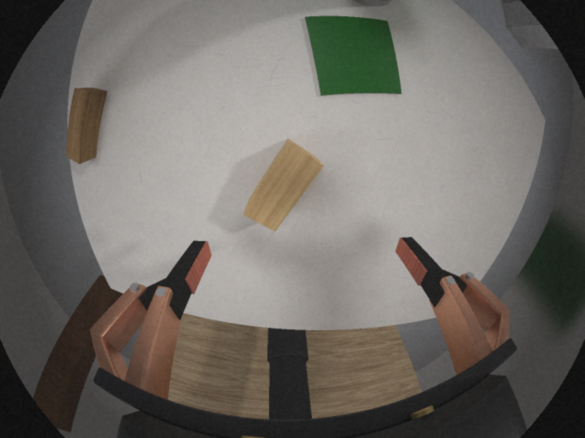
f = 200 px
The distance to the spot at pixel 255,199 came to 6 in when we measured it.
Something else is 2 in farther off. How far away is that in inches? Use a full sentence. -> Going by the figure you gave, it's 8 in.
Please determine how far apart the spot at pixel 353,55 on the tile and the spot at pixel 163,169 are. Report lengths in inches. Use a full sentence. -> The 3D distance between the spot at pixel 353,55 on the tile and the spot at pixel 163,169 comes to 8 in.
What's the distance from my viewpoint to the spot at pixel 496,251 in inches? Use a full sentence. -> The depth at the spot at pixel 496,251 is 10 in.
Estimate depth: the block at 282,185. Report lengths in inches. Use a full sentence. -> Seen from the camera, the block at 282,185 lies at a depth of 6 in.
